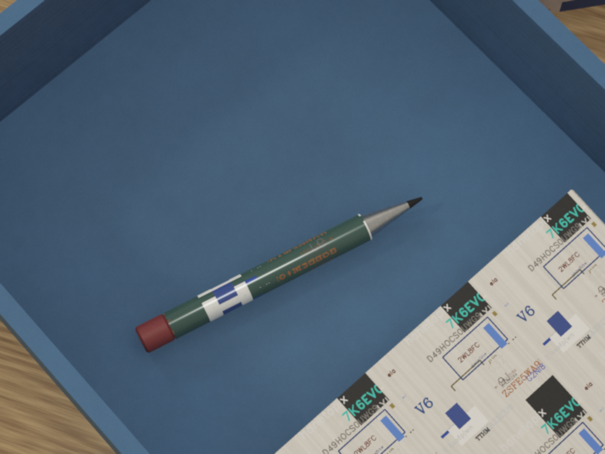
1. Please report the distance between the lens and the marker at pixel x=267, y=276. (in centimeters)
Depth: 74.5 centimetres.
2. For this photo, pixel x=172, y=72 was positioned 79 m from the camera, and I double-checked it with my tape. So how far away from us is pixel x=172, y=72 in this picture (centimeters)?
I think there's been a mix-up: it looks like 79 centimetres, not 79 m.
